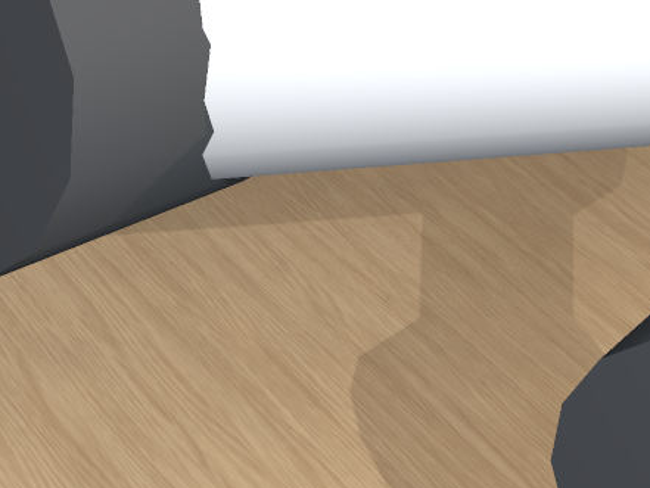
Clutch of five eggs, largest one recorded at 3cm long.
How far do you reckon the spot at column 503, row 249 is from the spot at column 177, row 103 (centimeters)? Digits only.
67.2
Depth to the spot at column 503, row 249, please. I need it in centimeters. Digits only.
94.9
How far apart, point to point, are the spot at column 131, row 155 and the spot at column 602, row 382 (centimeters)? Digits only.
17.8
